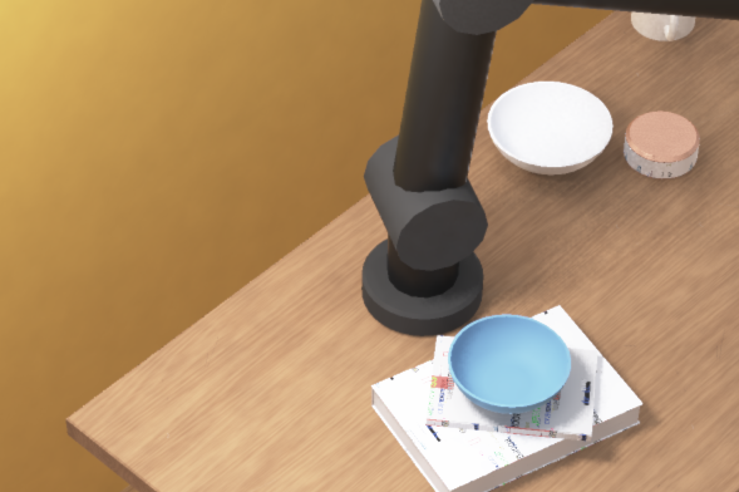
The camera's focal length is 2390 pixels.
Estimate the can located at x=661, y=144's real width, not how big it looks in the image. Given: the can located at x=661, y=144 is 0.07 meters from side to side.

0.07 meters.

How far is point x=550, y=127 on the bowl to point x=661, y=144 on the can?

0.12 meters.

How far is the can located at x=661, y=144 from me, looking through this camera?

2.29 meters.

